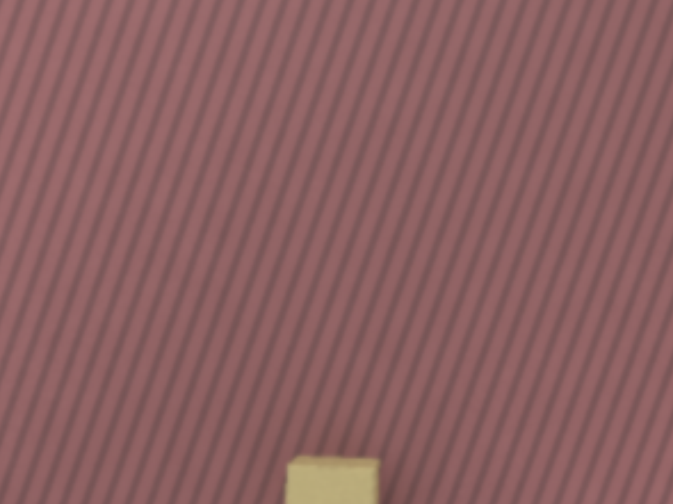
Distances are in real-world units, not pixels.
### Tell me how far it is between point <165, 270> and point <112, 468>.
82 mm or so.

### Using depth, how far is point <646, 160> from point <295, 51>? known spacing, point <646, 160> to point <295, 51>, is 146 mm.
I get 146 mm.

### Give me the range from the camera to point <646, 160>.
416 mm.

